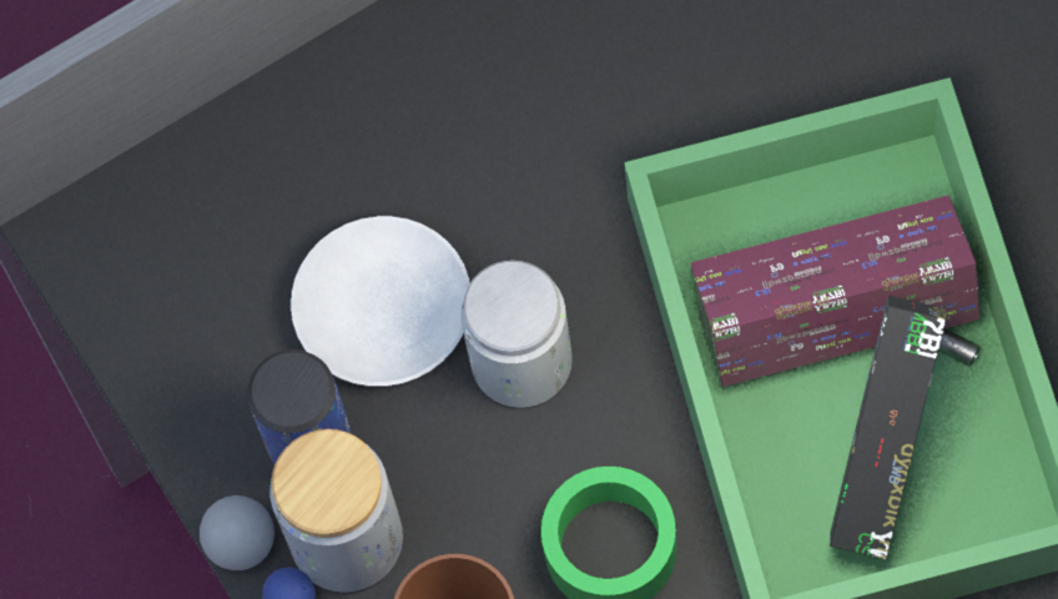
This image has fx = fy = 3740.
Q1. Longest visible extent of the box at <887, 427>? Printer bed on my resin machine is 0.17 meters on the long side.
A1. 0.19 meters.

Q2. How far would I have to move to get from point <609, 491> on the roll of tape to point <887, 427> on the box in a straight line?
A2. 0.22 meters.

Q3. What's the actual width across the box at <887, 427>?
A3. 0.05 meters.

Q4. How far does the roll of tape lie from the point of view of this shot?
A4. 2.84 meters.

